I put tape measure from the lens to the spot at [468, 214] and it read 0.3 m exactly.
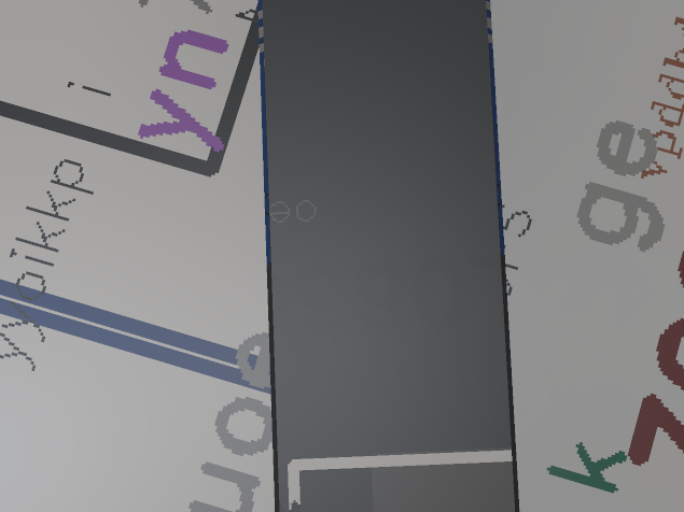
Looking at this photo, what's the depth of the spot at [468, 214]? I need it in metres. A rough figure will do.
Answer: 0.3
